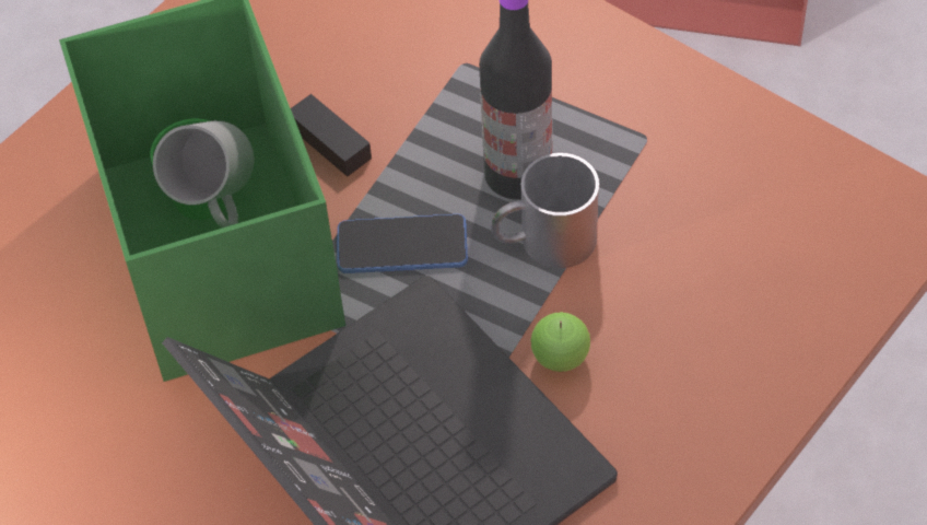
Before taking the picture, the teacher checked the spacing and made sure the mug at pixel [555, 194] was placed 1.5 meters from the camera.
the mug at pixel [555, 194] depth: 1.5 meters
